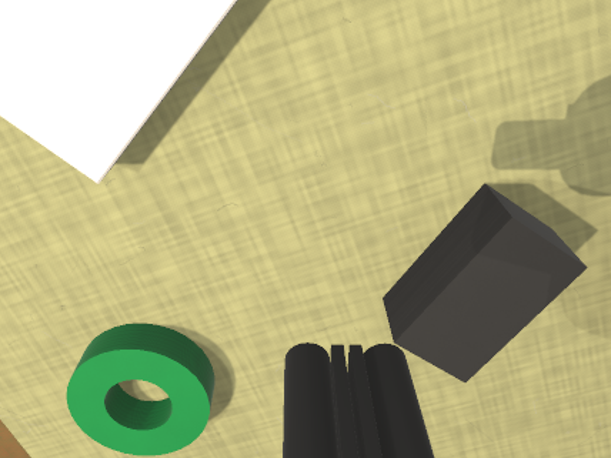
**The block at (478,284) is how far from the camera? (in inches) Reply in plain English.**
Somewhere near 8.5 inches.

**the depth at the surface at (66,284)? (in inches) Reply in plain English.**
Approximately 9.9 inches.

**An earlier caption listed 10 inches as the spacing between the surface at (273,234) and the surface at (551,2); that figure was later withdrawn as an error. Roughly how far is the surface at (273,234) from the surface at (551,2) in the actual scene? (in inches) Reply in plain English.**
Roughly 5.5 inches in a straight line.

